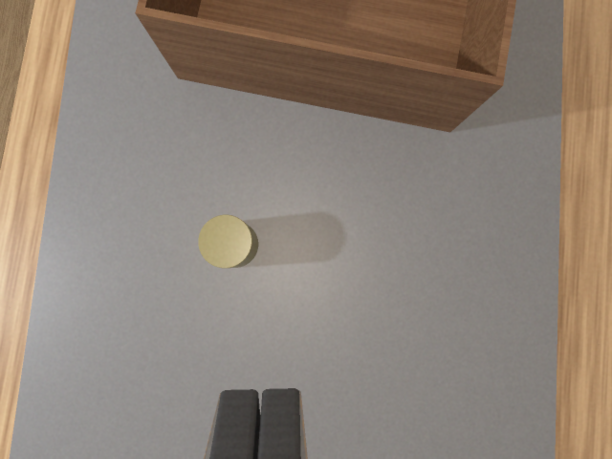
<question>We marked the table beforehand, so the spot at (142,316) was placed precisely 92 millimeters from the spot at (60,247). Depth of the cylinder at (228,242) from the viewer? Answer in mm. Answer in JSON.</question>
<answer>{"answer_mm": 286}</answer>
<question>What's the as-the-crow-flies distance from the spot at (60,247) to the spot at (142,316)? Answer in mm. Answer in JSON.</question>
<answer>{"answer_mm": 92}</answer>
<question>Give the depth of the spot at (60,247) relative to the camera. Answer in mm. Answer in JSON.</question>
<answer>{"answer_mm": 329}</answer>
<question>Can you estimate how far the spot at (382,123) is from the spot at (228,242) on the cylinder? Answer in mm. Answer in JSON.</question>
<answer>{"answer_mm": 174}</answer>
